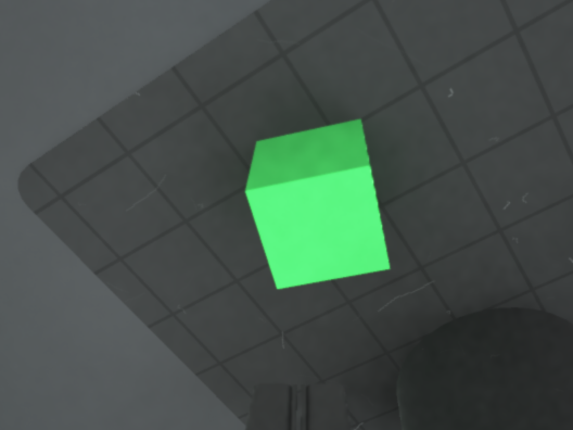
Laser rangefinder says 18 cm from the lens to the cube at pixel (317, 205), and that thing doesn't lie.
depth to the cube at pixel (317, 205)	18 cm.
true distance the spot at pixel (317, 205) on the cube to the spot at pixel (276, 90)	5 cm.
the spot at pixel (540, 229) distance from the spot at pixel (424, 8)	10 cm.
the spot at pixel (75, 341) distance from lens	27 cm.
